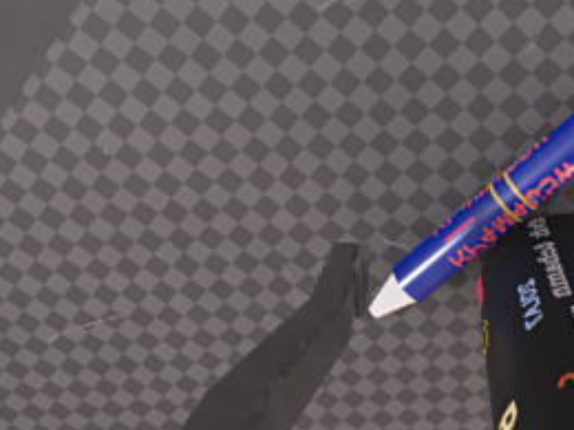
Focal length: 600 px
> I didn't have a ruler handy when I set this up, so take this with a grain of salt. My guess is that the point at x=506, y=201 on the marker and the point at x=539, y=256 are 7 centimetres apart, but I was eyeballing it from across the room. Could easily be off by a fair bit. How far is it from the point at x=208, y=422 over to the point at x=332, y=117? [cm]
Somewhere around 13 centimetres.
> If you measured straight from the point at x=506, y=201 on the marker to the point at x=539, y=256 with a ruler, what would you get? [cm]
Just about 2 centimetres.
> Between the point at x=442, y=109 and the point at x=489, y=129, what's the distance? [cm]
The distance is about 2 centimetres.
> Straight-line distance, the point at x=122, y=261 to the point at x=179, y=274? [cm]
About 2 centimetres.
